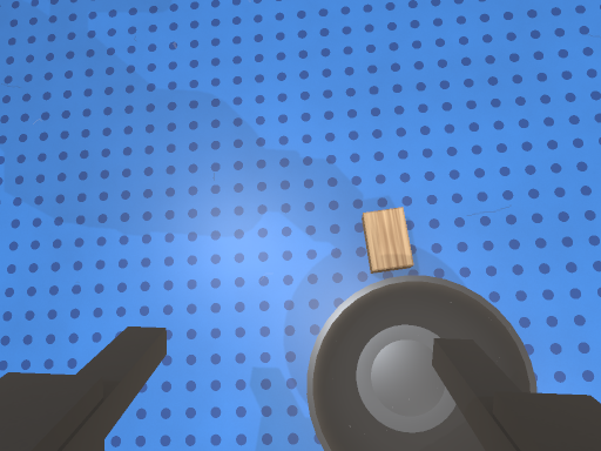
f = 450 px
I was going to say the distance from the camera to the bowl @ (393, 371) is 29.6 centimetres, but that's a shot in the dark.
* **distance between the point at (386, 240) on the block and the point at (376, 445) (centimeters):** 10.7
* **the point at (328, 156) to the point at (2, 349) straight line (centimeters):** 23.2
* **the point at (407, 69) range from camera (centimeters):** 28.4
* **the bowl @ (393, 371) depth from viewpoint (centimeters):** 24.6
